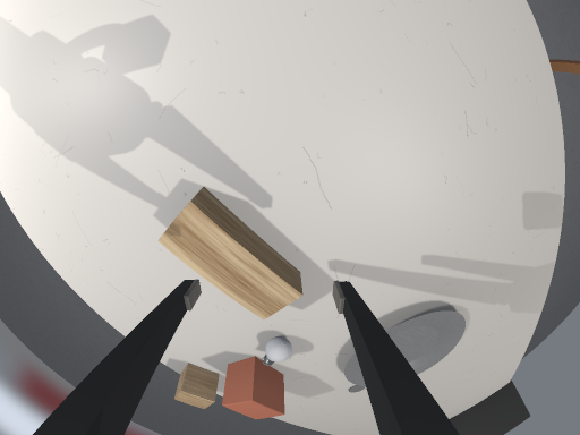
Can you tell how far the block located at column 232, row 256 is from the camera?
14.3 centimetres, roughly.

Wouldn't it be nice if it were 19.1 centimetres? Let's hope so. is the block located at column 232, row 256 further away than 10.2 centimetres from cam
Yep.

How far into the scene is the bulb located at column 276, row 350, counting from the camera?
Somewhere near 19.6 centimetres.

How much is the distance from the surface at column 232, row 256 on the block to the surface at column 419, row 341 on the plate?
That's roughly 24.4 centimetres.

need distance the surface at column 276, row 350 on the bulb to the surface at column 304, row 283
~7.2 centimetres

